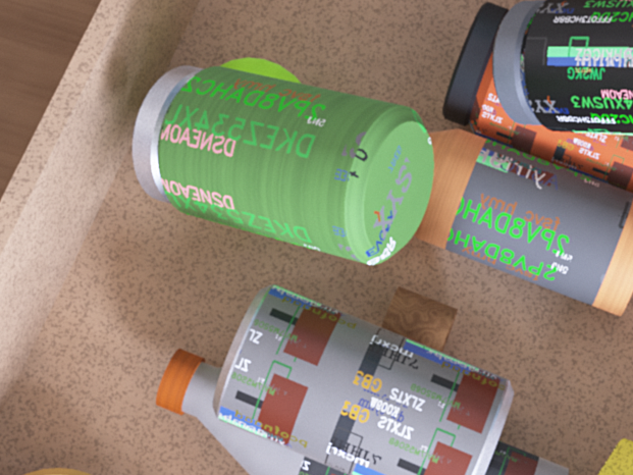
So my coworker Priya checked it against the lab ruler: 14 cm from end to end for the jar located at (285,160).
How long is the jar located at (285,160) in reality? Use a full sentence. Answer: Along its longest axis, the jar located at (285,160) measures 14 cm.
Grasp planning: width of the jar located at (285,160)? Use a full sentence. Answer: For the jar located at (285,160), the width is 7 cm.
